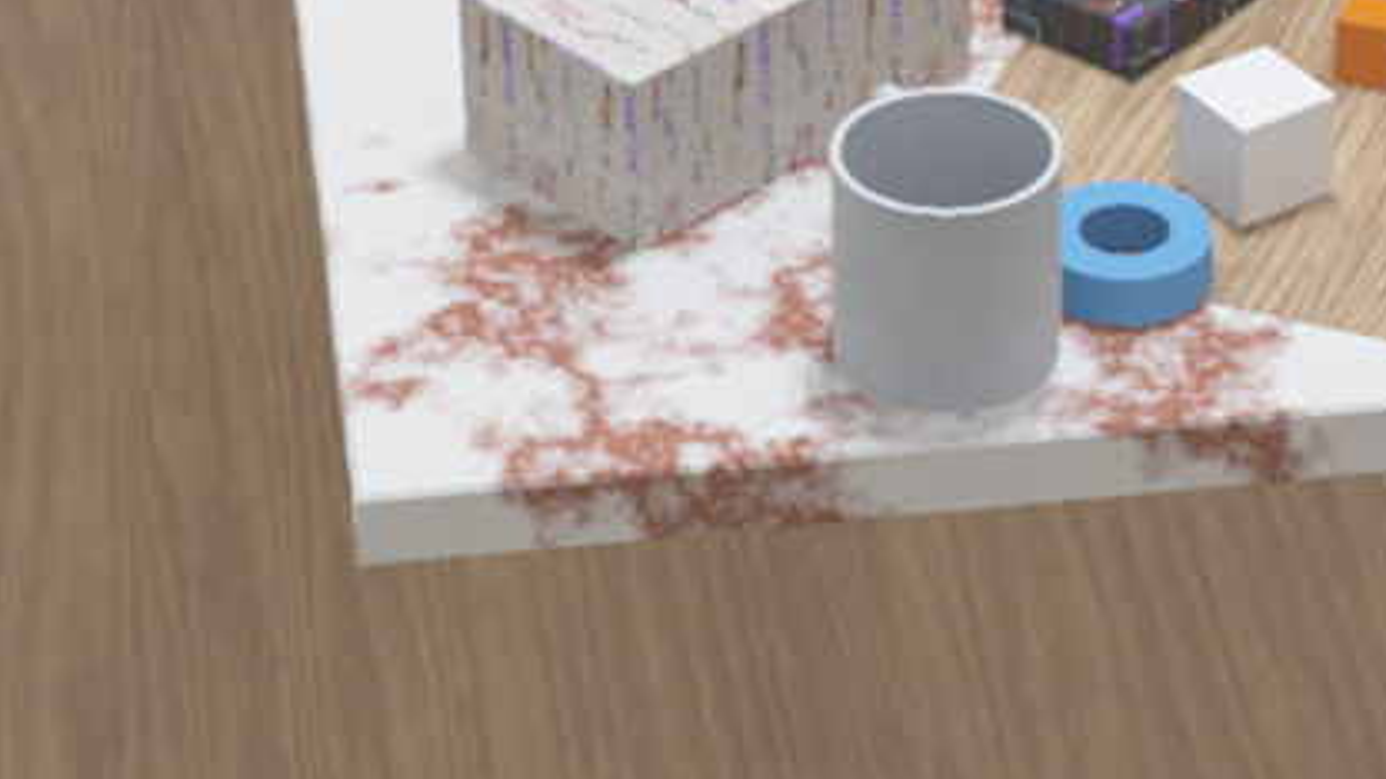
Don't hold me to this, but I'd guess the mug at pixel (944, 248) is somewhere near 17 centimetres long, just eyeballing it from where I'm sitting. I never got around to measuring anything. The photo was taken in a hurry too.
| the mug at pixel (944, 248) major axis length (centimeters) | 11 |
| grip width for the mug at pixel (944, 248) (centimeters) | 8 |
